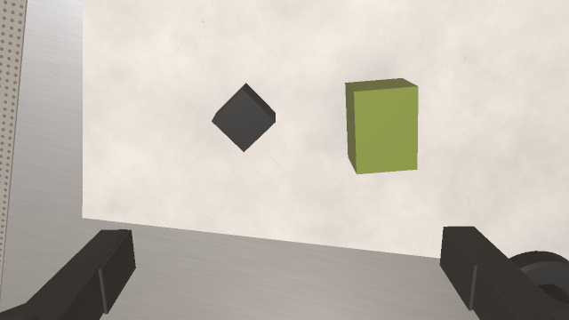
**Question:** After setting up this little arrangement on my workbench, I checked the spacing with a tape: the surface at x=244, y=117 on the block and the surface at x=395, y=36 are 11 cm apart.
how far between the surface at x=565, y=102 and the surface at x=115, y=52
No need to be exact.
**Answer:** around 30 cm

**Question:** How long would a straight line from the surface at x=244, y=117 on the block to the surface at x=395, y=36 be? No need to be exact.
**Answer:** 11 cm

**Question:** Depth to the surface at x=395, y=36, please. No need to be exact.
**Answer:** around 29 cm

